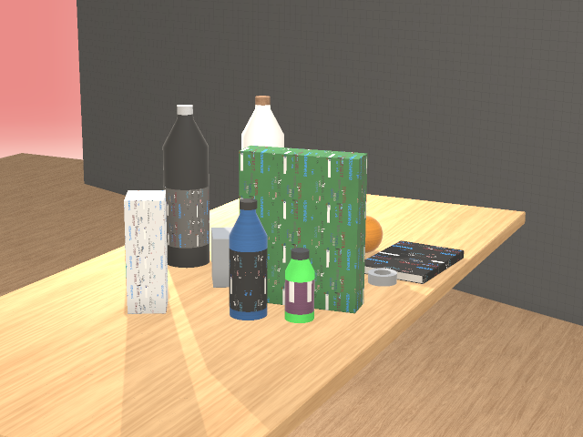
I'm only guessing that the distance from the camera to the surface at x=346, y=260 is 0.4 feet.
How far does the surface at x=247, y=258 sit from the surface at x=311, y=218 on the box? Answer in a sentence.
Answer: The direct distance between the surface at x=311, y=218 on the box and the surface at x=247, y=258 works out to 0.4 feet.
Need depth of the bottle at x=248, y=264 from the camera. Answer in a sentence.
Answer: The camera sees the bottle at x=248, y=264 at a depth of 5.6 feet.
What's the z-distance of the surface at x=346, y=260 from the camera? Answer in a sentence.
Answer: Measured from the camera, the surface at x=346, y=260 is 5.8 feet away.
